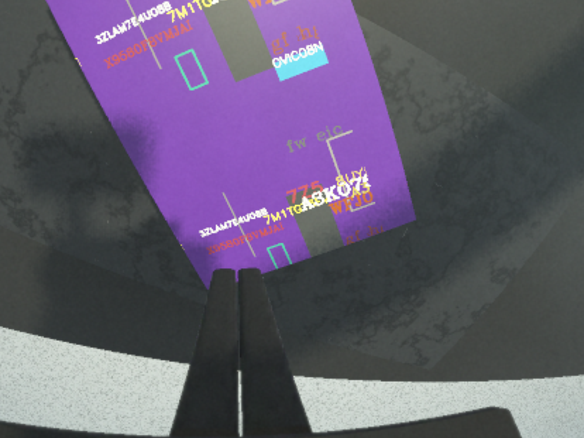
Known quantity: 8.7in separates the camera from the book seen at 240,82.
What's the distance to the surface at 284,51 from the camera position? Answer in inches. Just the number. 8.5
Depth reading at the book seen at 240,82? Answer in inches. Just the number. 8.7
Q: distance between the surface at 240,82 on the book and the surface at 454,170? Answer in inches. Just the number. 6.2
